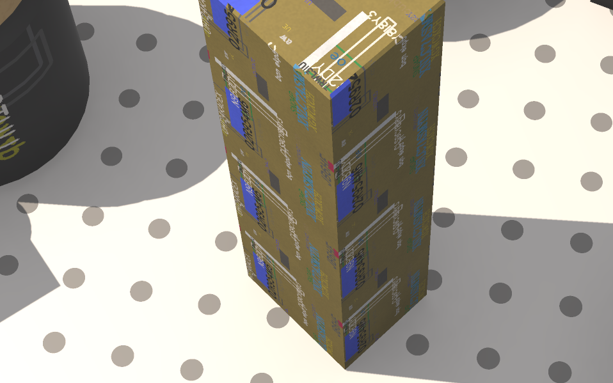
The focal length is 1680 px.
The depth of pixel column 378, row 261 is 49 centimeters.
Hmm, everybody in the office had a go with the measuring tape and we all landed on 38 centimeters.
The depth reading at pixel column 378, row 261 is 38 centimeters.
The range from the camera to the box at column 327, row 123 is 30 centimeters.
